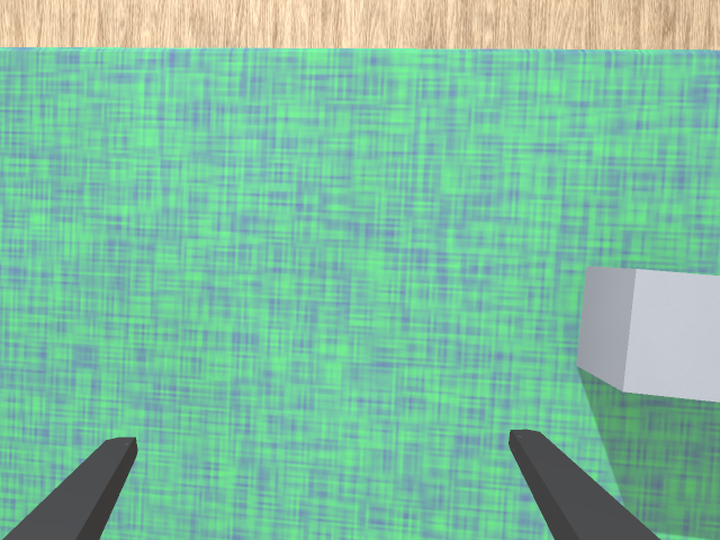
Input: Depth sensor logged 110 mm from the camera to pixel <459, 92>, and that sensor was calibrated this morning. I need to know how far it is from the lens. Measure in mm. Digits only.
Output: 110
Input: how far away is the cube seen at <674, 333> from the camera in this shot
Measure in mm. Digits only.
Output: 90
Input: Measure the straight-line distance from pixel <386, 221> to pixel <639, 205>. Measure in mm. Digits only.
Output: 51
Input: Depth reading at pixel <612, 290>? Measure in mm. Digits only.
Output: 98
